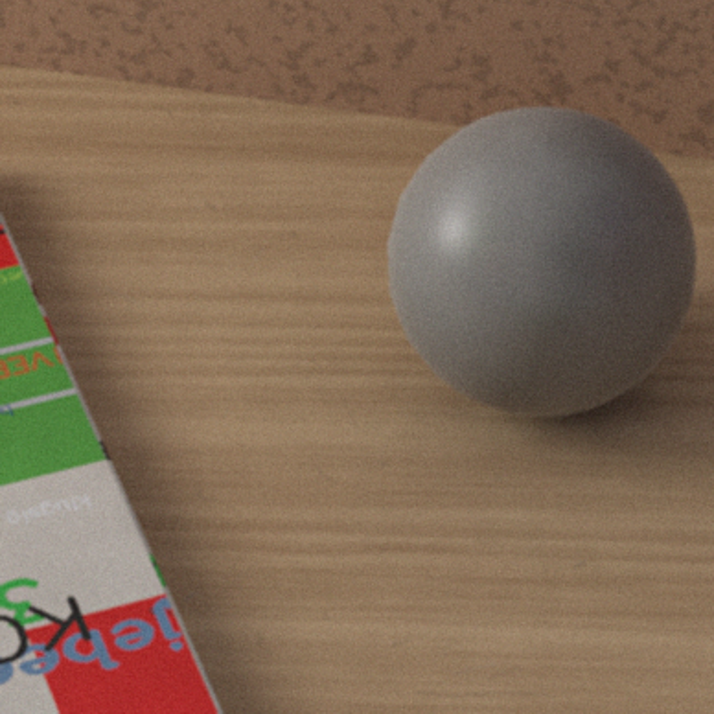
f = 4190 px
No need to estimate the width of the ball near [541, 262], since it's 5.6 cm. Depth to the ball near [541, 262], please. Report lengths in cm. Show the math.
Actual size ~ 5.6 cm (as stated)
Opposite edges: (389, 262), (696, 262)
Size in pixels = 696 - 389 = 307 px
Depth = focal length * actual size / size in pixels = 4190 * 5.6 / 307 = 76.4 cm
